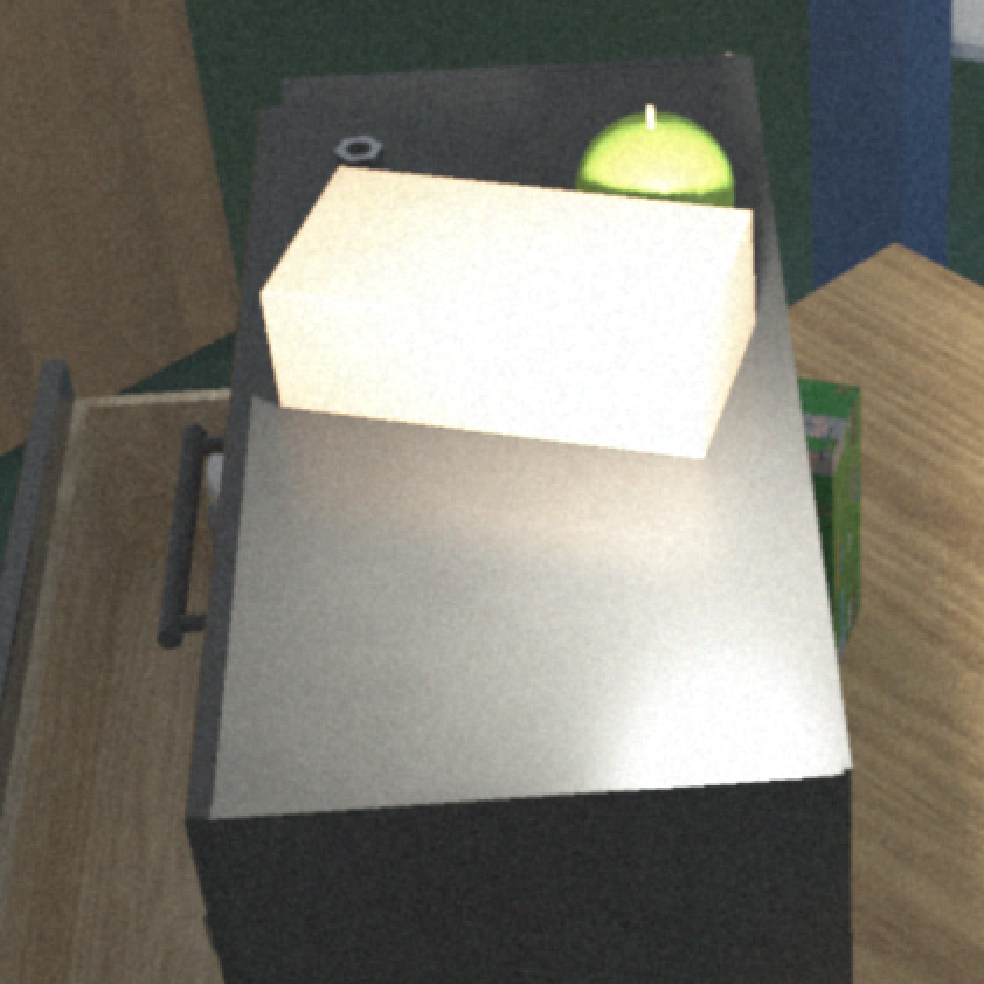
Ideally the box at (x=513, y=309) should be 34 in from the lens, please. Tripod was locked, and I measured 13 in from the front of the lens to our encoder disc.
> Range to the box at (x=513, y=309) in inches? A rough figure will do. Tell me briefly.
It's about 43 in away.
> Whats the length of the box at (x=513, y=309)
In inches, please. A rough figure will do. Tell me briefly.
It's 8 in long.
